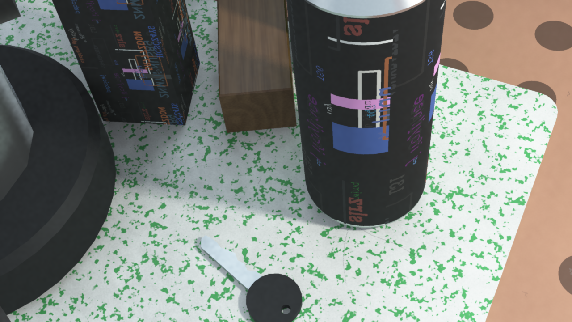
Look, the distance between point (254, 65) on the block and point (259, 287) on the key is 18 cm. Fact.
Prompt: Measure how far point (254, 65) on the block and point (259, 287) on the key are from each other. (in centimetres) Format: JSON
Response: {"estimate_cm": 18}

